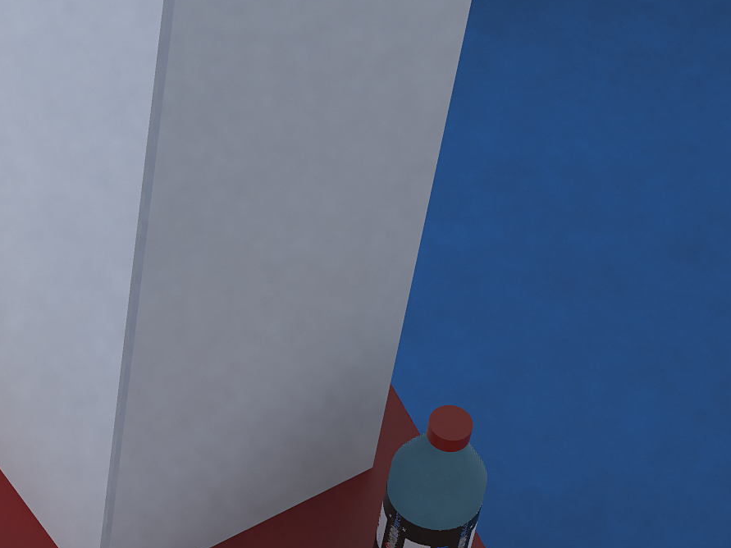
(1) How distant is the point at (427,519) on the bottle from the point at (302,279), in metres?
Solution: A string stretched from the point at (427,519) on the bottle to the point at (302,279) would measure 0.2 m.
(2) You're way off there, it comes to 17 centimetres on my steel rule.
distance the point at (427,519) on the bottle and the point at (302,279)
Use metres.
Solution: The point at (427,519) on the bottle and the point at (302,279) are 0.17 m apart.
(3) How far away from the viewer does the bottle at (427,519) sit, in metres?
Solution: The range from the camera to the bottle at (427,519) is 2.08 m.
